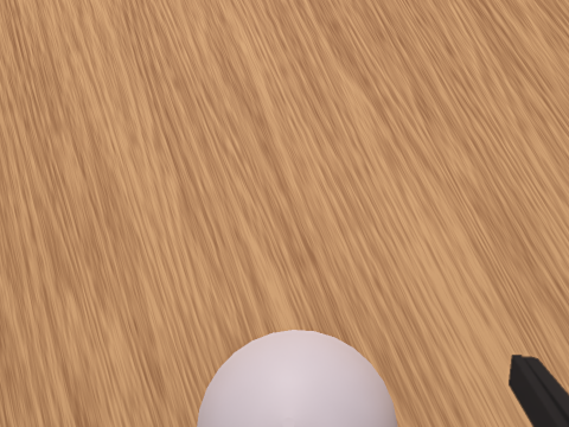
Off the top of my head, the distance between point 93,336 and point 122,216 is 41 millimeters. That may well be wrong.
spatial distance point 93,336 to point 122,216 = 55 millimeters.
